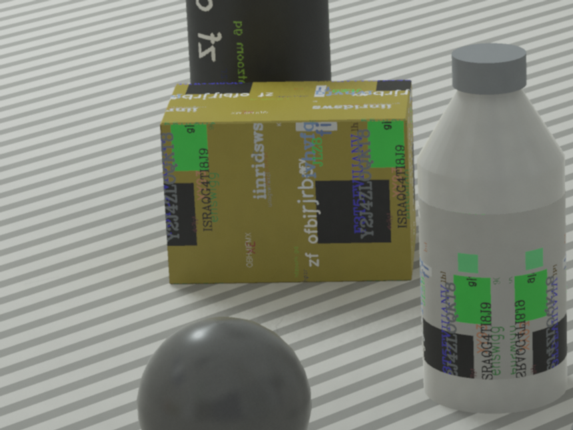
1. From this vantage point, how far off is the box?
1.308 m
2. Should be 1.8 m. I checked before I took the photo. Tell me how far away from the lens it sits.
1.8 m
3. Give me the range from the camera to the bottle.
1.578 m
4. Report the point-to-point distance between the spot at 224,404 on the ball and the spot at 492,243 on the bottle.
0.195 m
